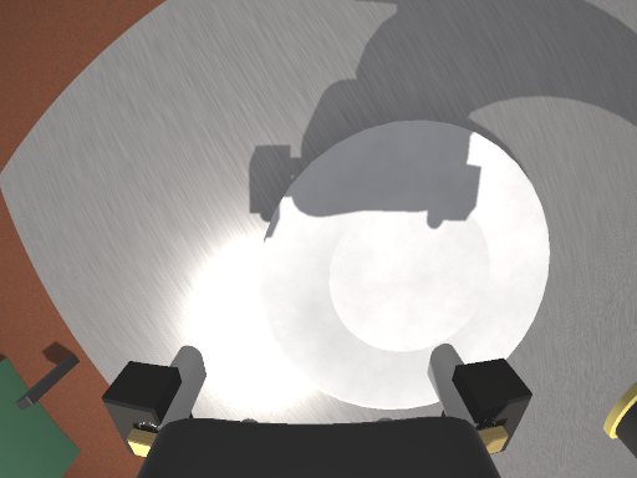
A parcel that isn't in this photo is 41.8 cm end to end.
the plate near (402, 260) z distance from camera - 20.9 cm.
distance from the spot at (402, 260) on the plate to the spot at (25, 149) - 34.1 cm.
